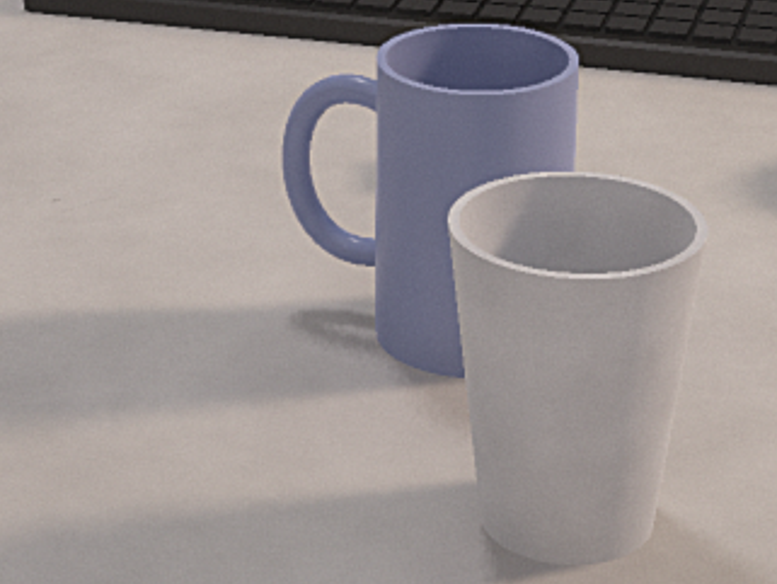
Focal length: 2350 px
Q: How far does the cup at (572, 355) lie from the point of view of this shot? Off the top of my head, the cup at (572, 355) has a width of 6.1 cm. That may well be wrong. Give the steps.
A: Real size ≈ 5.9 cm
Edge pixels: (465, 368), (681, 368)
Size in the image = 681 - 465 = 216 px
Distance from the camera = focal length * real size / size in the image = 2350 * 5.9 / 216 = 64.2 cm
